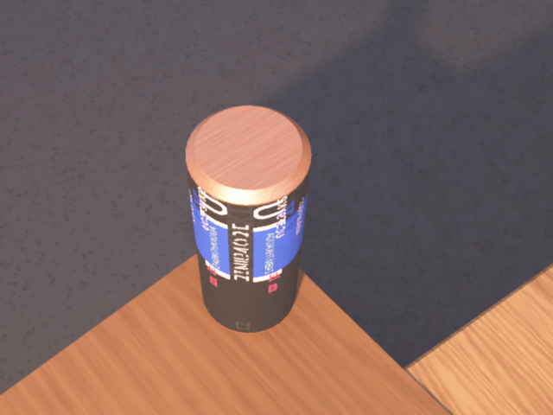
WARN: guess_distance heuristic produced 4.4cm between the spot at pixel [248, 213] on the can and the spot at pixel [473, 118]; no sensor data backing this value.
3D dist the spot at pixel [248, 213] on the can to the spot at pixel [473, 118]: 124cm
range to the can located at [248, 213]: 29.5cm
